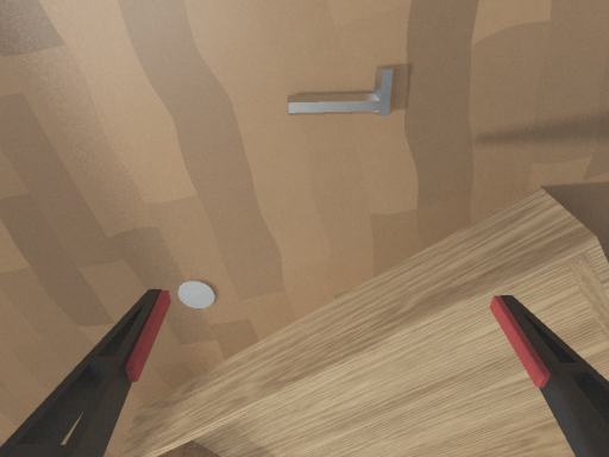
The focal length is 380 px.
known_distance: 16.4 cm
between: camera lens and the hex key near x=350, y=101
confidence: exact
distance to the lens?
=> 16.4 cm.
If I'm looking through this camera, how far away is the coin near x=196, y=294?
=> Approximately 23.1 cm.
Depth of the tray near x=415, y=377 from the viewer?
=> Approximately 27.2 cm.
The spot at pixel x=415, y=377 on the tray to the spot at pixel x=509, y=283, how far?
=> Approximately 13.1 cm.
